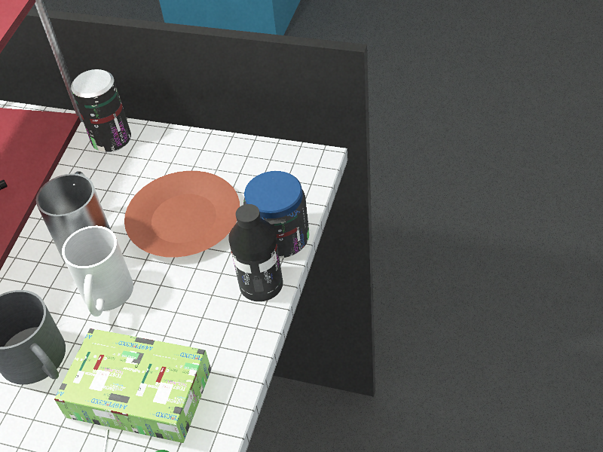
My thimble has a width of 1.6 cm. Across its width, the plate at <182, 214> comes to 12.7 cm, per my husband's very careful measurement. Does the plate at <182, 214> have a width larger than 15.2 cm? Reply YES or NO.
NO

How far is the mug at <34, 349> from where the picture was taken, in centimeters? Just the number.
75.4

